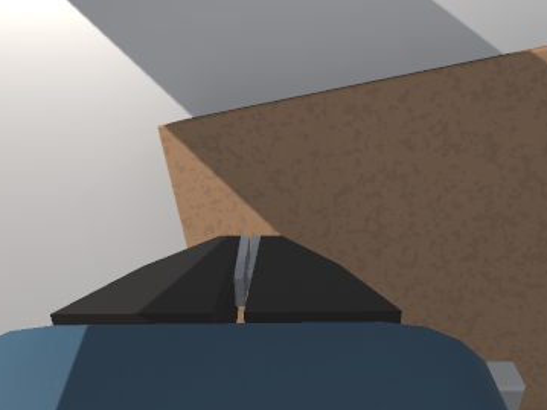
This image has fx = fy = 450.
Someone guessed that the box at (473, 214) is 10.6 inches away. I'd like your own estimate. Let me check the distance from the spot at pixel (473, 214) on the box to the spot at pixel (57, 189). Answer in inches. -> 6.2 inches
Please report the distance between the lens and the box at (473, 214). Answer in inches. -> 5.5 inches
